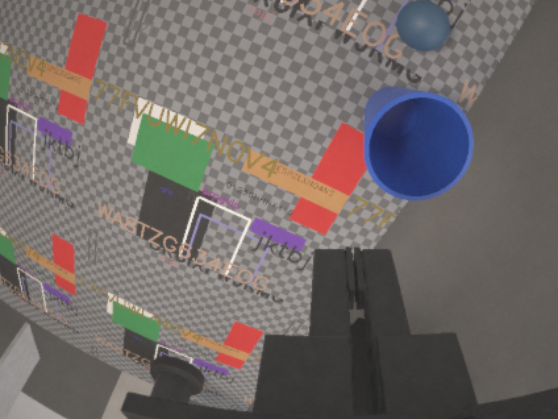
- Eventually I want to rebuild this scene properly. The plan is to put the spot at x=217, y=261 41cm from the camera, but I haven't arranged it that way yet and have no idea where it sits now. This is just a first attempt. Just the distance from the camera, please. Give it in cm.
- around 35.3 cm
